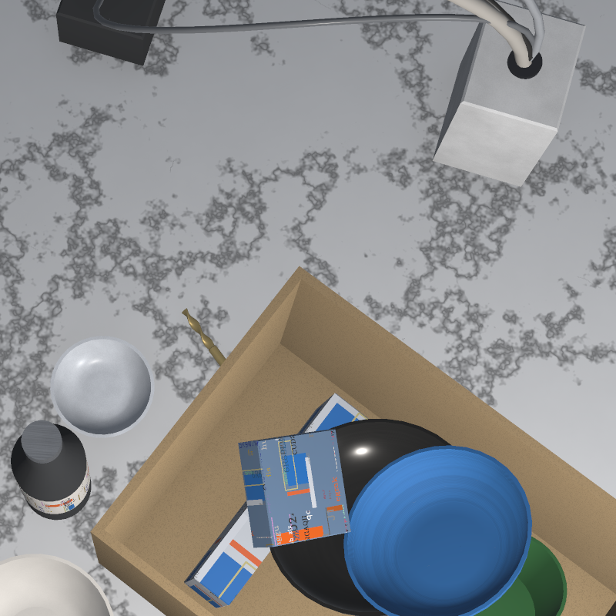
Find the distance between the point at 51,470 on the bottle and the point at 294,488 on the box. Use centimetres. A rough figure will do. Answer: 19 centimeters.
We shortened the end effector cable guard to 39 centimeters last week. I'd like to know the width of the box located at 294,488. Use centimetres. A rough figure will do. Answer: 8 centimeters.
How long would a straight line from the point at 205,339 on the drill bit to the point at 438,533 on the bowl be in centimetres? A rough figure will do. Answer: 31 centimeters.
